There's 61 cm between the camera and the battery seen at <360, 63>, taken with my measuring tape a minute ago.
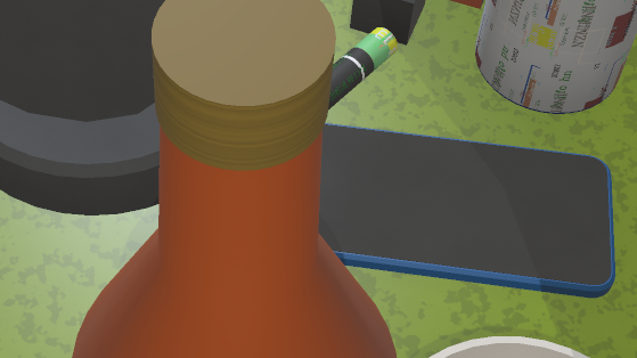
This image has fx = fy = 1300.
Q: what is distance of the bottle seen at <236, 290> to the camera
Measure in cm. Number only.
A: 25.4
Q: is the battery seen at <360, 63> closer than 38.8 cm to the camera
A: no
